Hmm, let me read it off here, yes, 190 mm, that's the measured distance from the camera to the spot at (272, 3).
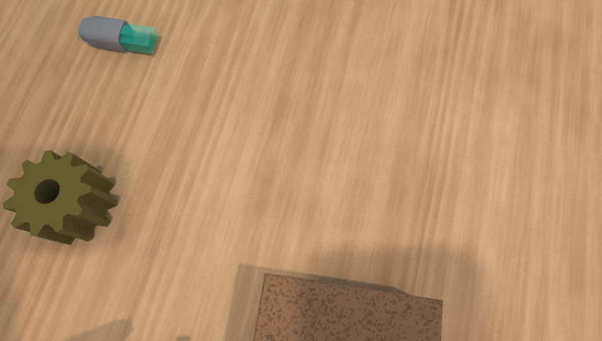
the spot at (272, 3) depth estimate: 190 mm.
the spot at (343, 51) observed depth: 180 mm.
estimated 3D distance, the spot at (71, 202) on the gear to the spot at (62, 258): 29 mm.
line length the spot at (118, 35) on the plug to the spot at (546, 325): 197 mm.
